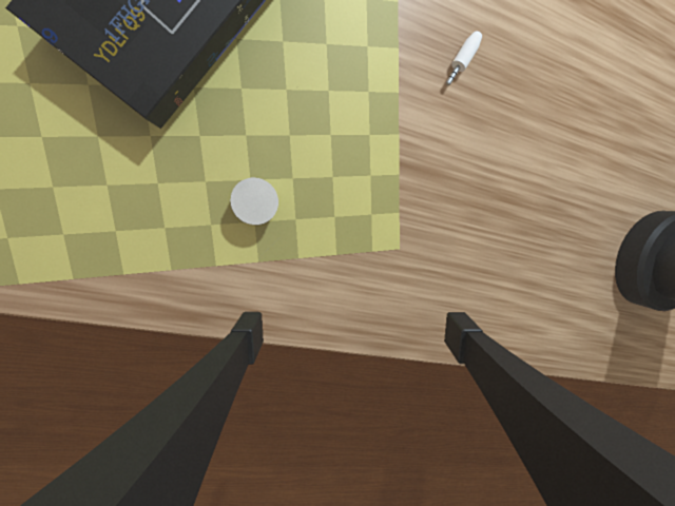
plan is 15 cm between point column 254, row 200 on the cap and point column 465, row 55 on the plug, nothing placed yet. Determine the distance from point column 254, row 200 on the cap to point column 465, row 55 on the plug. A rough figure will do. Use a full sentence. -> In the real scene, point column 254, row 200 on the cap and point column 465, row 55 on the plug are separated by 17 cm, point to point.
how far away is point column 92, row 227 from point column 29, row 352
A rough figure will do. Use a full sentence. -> In the real scene, point column 29, row 352 and point column 92, row 227 are separated by 83 cm, point to point.
